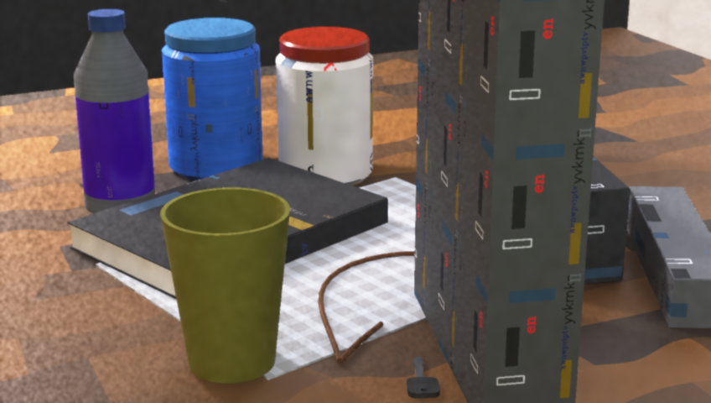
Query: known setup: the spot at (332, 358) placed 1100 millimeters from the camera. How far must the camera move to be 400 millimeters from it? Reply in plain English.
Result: That comes to 700 millimeters.
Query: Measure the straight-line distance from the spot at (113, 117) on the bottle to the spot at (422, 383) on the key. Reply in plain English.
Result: Straight-line distance, the spot at (113, 117) on the bottle to the spot at (422, 383) on the key: 526 millimeters.
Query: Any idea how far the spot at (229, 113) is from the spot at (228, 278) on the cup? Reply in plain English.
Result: The direct distance between the spot at (228, 278) on the cup and the spot at (229, 113) works out to 516 millimeters.
